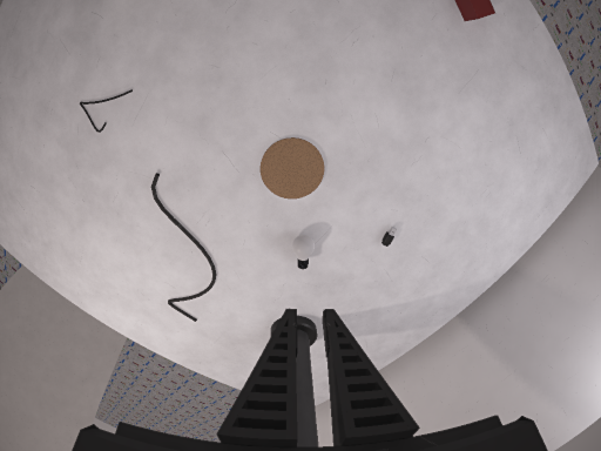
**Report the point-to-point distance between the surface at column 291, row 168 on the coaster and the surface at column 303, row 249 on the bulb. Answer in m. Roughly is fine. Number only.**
0.11

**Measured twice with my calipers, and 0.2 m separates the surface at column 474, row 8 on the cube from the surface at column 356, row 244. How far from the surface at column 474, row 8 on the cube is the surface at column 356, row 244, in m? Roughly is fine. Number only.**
0.2

